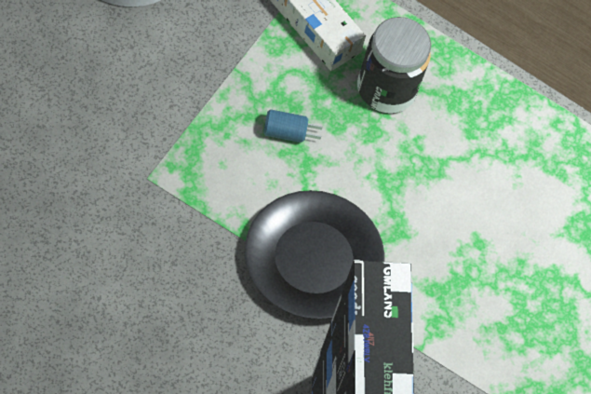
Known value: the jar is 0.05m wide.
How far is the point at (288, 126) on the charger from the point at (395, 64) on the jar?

0.1m

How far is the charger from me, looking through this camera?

1.42m

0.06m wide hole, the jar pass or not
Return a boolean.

true

